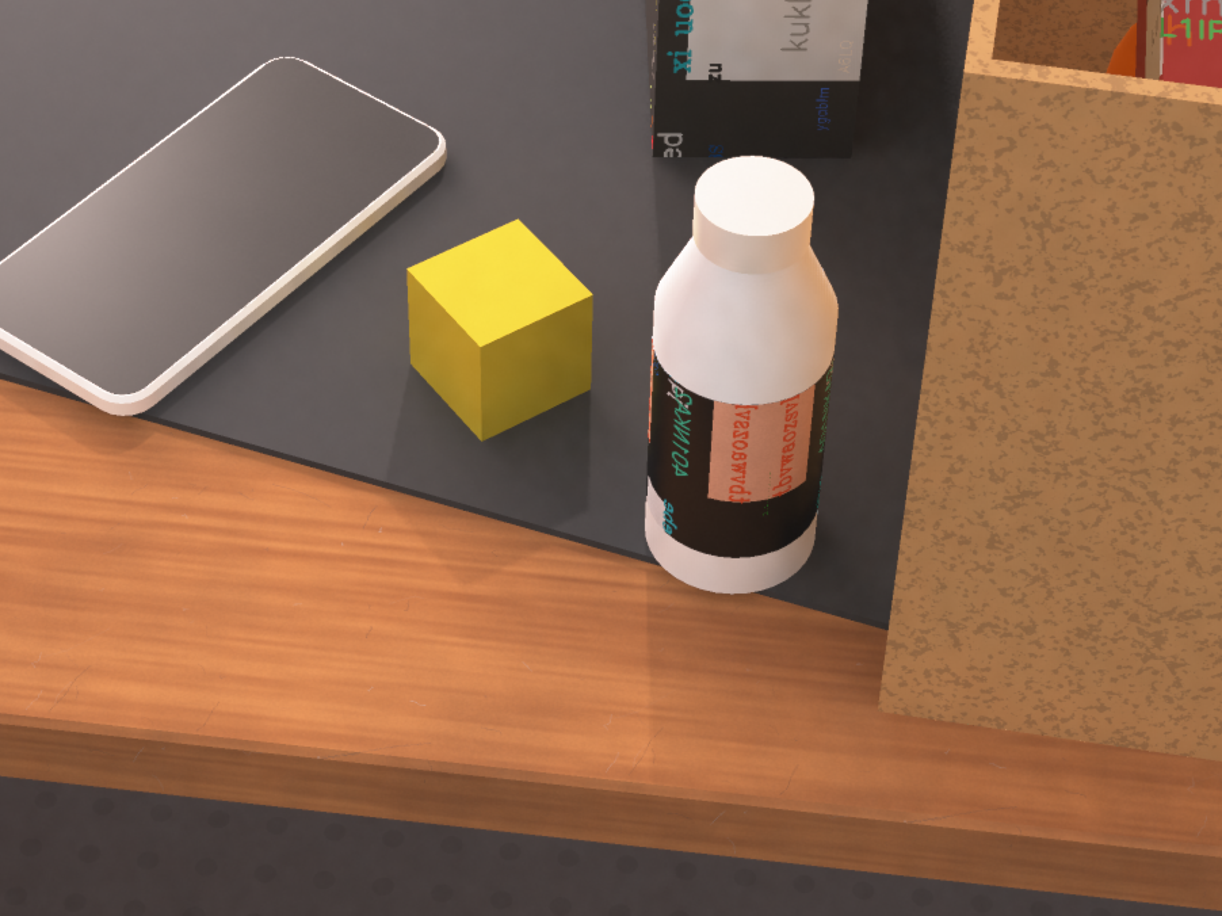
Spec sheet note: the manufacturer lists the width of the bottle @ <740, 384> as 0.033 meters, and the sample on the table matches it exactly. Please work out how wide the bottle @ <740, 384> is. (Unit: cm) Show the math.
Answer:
Physical size ≈ 3.3 cm (from the question)
No estimate is needed, so the answer is 3.3 cm.
